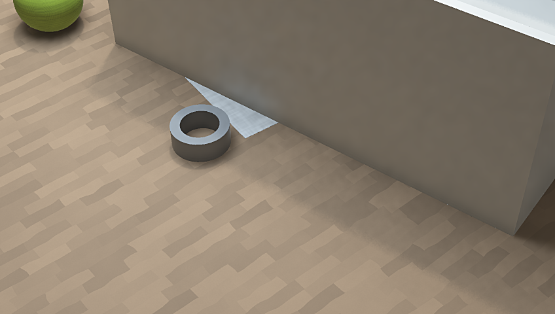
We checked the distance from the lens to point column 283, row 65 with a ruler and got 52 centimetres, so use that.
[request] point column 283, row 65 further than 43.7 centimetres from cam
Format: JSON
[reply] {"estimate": true}
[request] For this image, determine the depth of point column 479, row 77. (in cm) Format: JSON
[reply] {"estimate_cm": 43.3}
